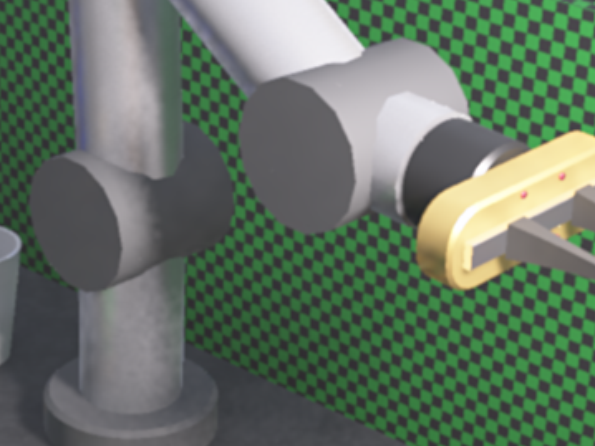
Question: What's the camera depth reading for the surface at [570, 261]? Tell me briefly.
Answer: Depth: 107.4 cm.

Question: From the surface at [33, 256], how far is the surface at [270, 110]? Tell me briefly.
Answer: Straight line: 82.3 cm.

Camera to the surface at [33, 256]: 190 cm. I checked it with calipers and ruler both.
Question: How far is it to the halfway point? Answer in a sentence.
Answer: Going by the figure you gave, it's 95 cm.

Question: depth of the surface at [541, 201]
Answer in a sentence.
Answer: That's 108.2 cm.

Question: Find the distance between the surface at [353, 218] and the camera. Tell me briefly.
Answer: 114.6 cm.

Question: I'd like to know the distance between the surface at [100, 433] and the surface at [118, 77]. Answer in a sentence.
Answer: I get 25.5 cm.

